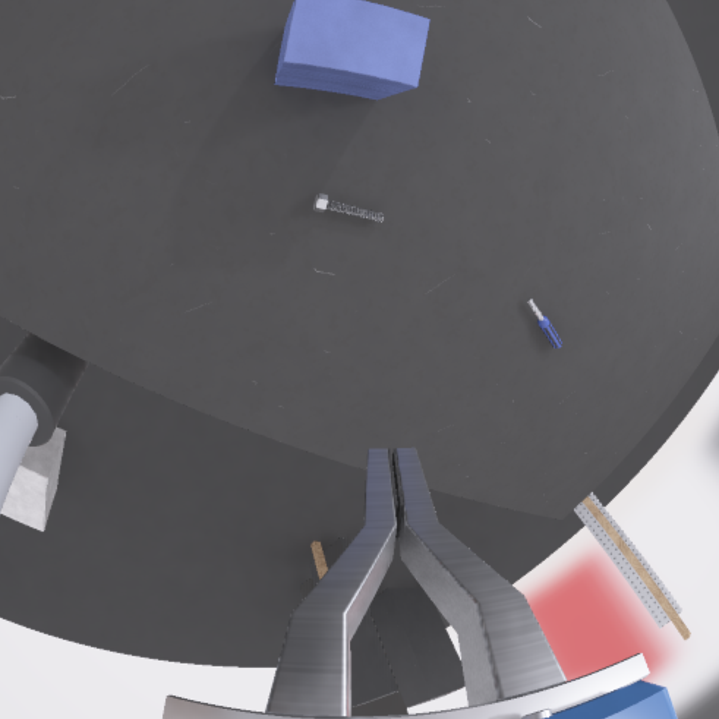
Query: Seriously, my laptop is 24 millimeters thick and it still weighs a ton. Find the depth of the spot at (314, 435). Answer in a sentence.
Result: Measured from the camera, the spot at (314, 435) is 396 millimeters away.
